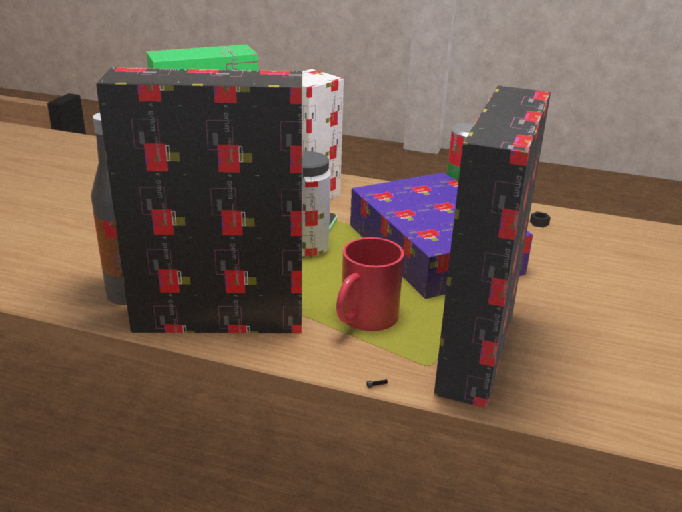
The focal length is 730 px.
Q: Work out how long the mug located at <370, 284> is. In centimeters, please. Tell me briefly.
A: The overall length of the mug located at <370, 284> works out to 11.2 cm.
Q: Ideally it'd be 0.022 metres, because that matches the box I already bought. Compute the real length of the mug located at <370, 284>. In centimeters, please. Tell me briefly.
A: The longest visible dimension of the mug located at <370, 284> is 11.2 cm.
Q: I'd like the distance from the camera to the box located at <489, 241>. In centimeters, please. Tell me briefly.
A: The box located at <489, 241> has a depth from the camera of 66.3 cm.
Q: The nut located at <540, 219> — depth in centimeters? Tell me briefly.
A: Measured from the camera, the nut located at <540, 219> is 110.8 cm away.
